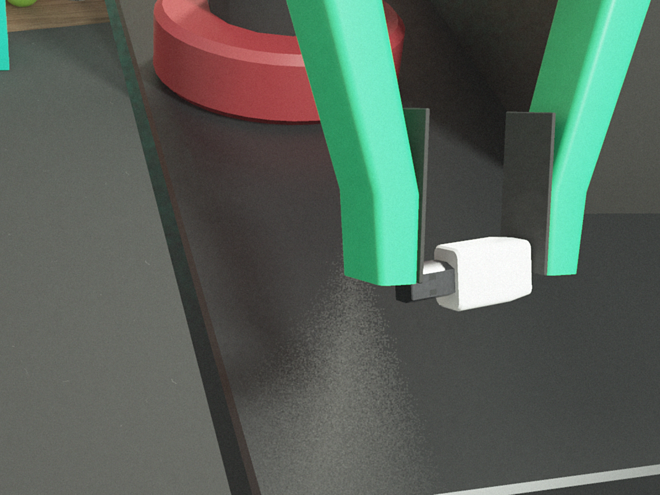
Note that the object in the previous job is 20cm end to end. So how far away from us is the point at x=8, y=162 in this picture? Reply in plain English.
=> The distance from the camera to the point at x=8, y=162 is 182.8cm.
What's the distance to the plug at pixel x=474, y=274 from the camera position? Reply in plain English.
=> The plug at pixel x=474, y=274 sits 24.6cm from the camera.
